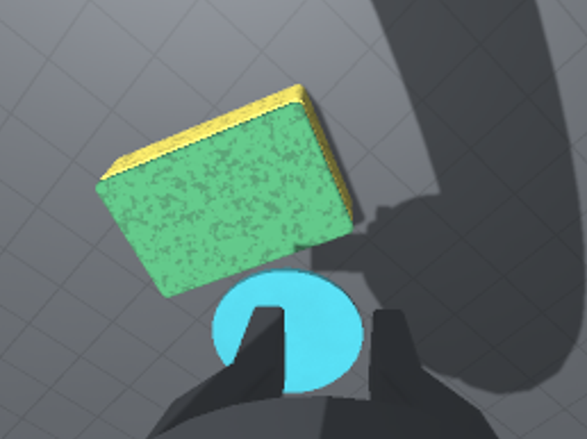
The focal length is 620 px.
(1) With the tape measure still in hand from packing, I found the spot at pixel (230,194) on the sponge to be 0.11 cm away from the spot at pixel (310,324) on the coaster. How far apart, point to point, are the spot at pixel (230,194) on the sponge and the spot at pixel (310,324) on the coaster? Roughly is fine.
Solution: About 0.11 m, going by the photo. Is 0.11 cm a typo?
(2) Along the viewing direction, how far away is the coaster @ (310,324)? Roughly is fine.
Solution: approx. 0.36 m
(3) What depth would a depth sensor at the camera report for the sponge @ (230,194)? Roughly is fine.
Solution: approx. 0.29 m
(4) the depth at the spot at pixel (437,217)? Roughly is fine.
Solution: approx. 0.33 m
